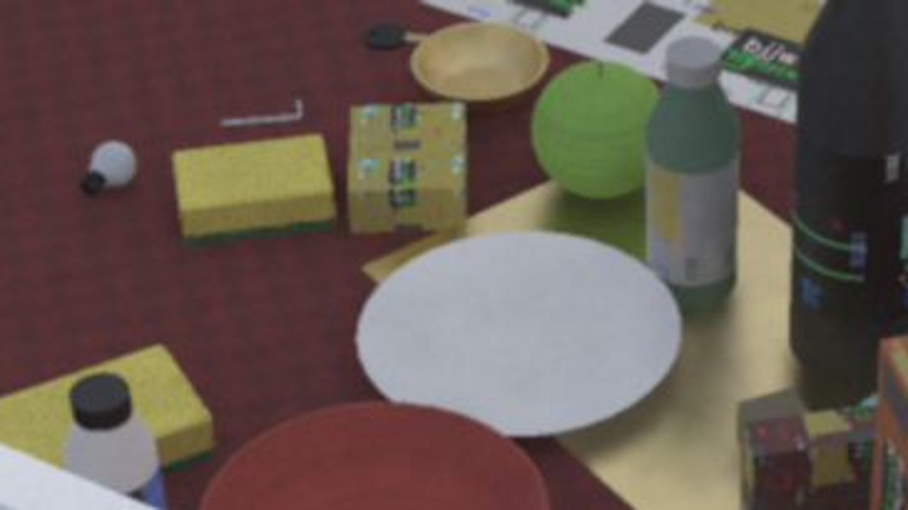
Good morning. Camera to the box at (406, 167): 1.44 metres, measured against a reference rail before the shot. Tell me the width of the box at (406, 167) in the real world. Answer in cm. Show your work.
Depth ≈ 144.0 cm (given)
Endpoints: (349, 167), (463, 167)
Apparent size = 463 − 349 = 114 px
Focal length ≈ 3010 px
True size = depth × apparent size ÷ focal length = 144.0 × 114 ÷ 3010 = 5.5 cm
